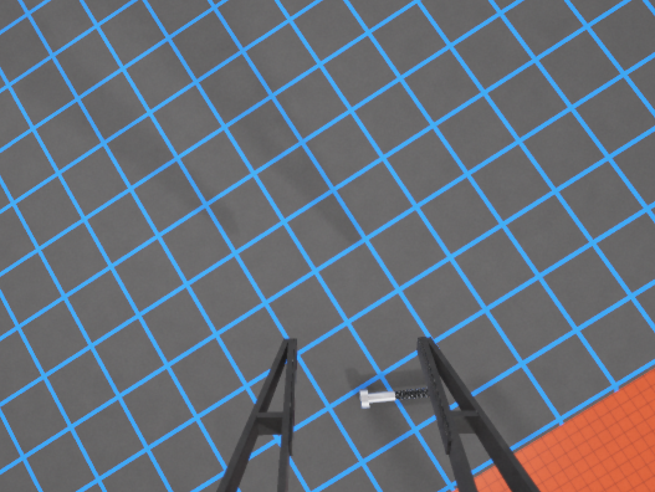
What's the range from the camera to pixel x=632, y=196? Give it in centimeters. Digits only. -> 15.2
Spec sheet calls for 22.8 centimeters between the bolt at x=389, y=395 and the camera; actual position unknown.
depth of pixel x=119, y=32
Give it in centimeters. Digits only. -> 16.6
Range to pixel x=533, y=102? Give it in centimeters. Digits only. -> 15.5
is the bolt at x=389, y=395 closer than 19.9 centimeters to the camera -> Yes
